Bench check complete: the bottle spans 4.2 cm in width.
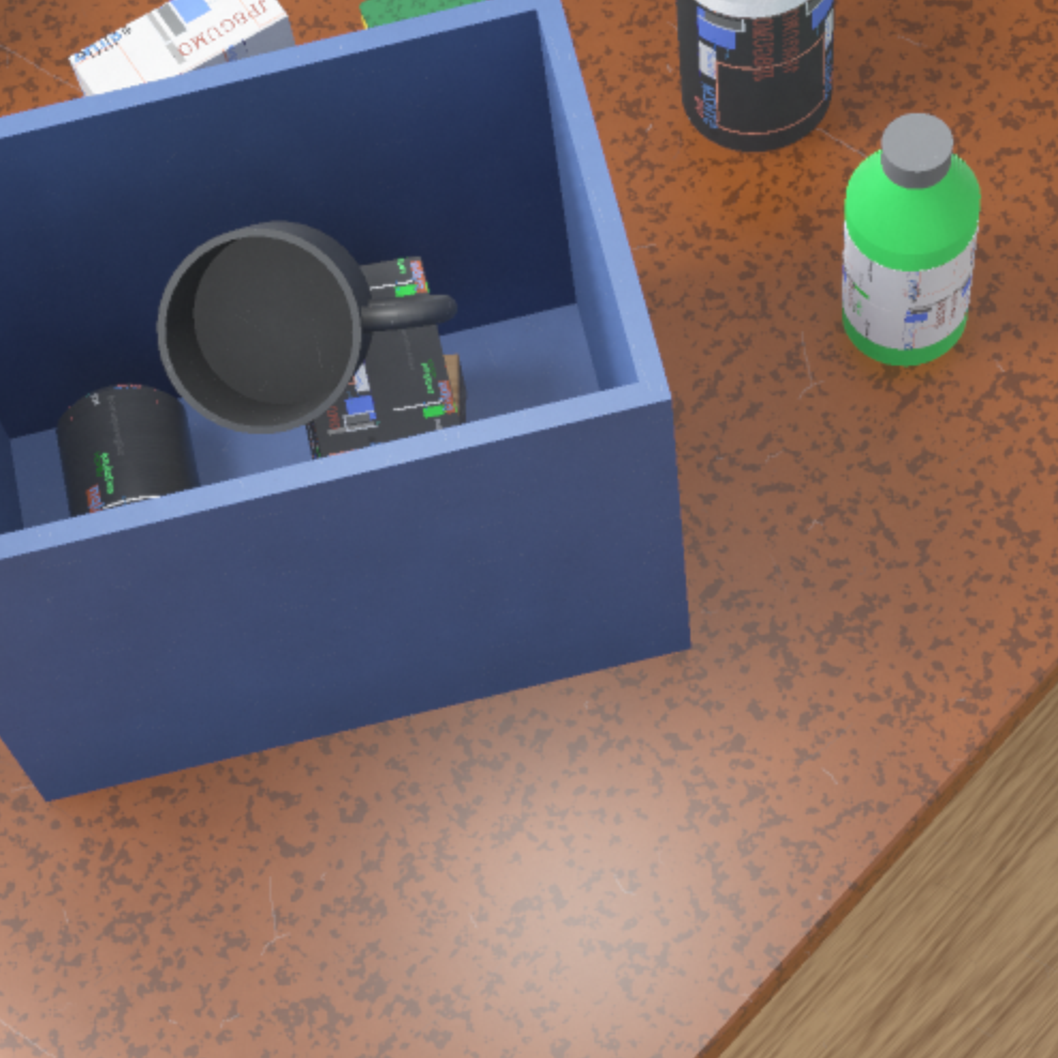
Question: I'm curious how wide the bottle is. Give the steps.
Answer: Actual span ≈ 4.2 cm, as given
There's nothing to calculate: the width is 4.2 cm.
